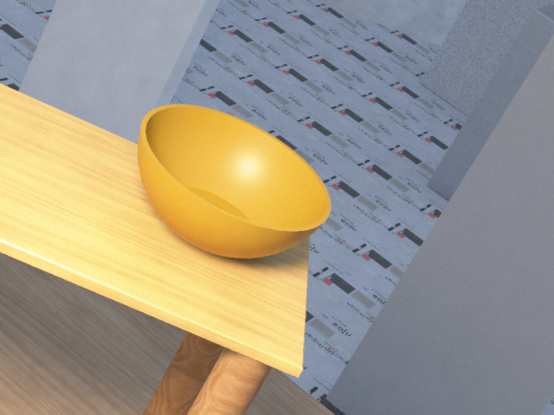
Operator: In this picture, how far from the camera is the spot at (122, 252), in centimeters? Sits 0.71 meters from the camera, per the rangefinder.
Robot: The stated value is 71 cm.
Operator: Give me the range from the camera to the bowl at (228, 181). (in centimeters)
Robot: The camera is 80.1 cm from the bowl at (228, 181).
